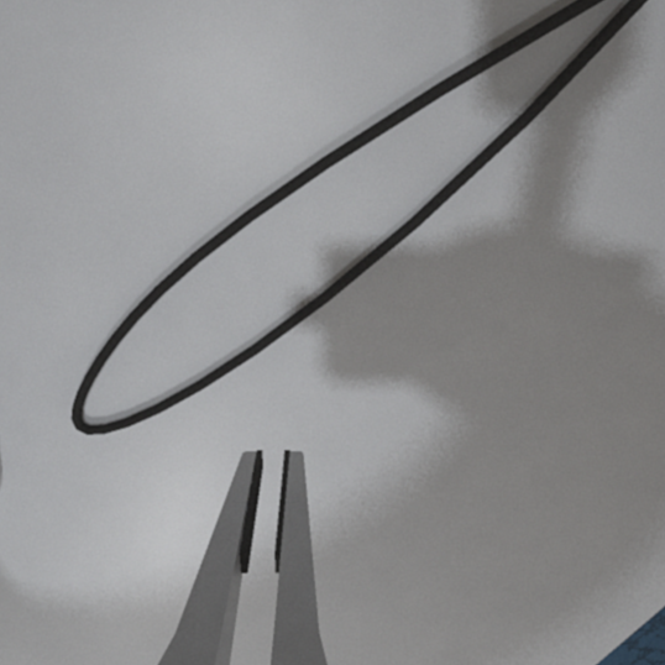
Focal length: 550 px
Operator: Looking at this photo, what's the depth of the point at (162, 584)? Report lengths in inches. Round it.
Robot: The depth is 15 inches.
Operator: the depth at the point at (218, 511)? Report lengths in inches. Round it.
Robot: Roughly 14 inches from the viewpoint.
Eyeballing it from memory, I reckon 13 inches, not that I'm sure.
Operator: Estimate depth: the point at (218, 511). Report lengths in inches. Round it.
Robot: The point at (218, 511) sits about 14 inches away.
